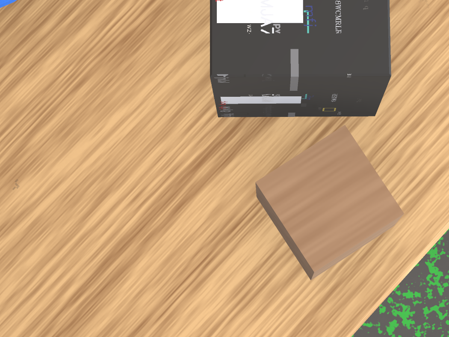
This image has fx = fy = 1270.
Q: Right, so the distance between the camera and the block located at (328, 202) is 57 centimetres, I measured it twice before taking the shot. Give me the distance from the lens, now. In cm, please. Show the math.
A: Depth ≈ 57.0 cm (as stated)
So the depth is 57.0 cm.
